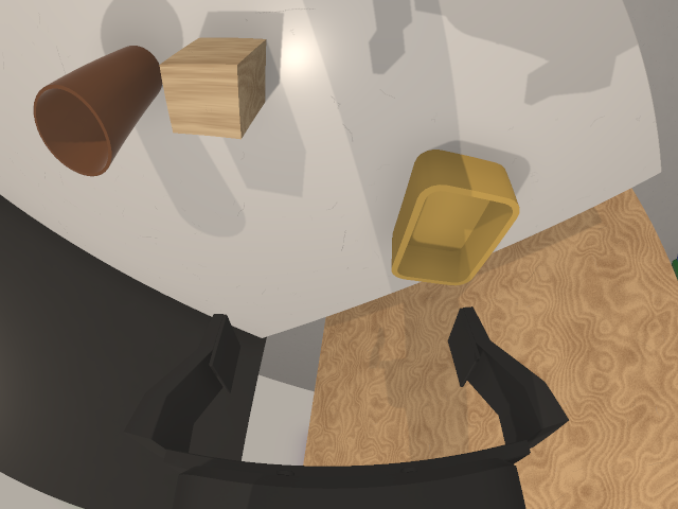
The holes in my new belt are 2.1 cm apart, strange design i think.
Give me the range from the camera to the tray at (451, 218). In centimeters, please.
29.4 cm
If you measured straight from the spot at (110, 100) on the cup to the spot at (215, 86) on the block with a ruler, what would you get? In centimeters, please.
7.3 cm
